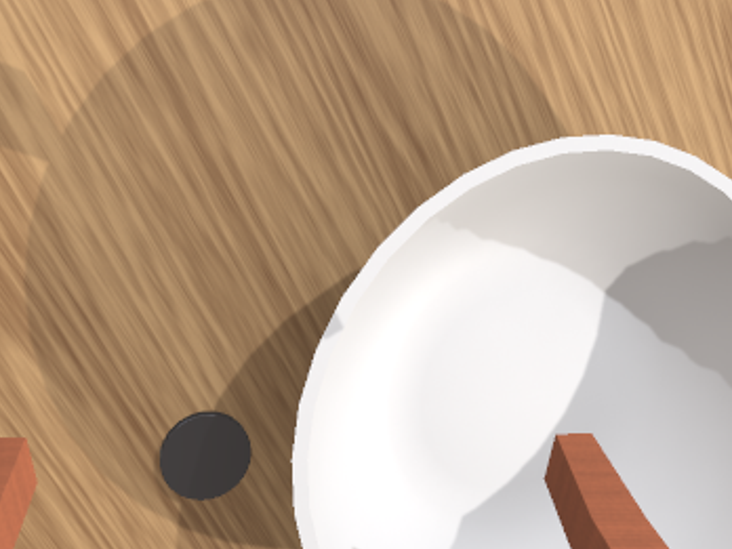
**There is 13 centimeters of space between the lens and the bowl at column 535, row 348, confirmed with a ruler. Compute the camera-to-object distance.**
13 centimeters

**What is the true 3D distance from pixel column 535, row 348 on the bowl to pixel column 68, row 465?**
7.8 centimeters

